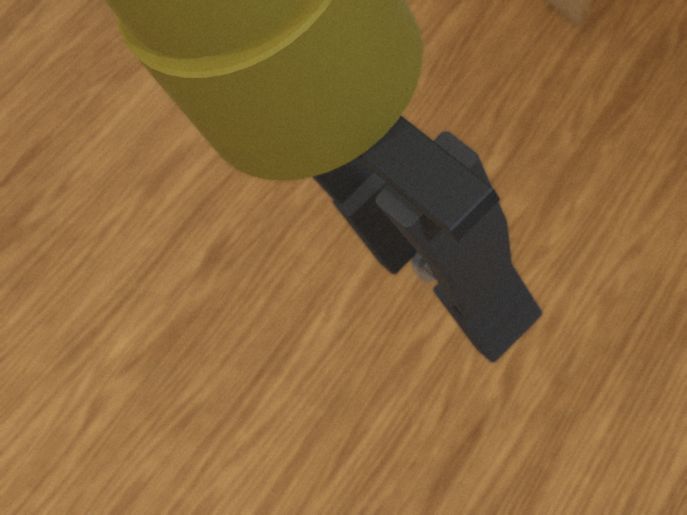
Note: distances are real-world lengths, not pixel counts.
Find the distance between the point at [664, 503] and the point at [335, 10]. approximately 1266 millimeters
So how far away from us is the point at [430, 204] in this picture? approximately 374 millimeters
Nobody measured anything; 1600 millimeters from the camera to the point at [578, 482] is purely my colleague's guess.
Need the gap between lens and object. approximately 1564 millimeters
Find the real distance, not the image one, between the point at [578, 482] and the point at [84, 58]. approximately 847 millimeters
